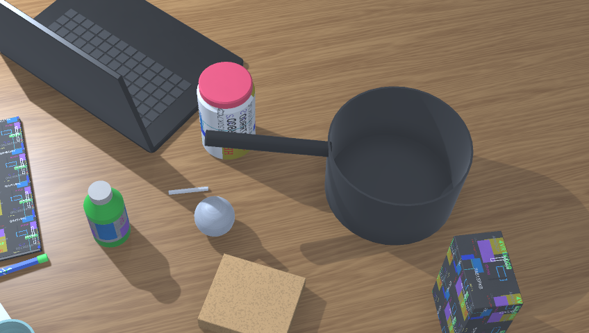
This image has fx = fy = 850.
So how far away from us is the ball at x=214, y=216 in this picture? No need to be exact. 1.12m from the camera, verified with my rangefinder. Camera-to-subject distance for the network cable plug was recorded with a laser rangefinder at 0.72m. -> 1.12m
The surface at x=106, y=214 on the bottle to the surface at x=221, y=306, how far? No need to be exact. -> about 0.19m
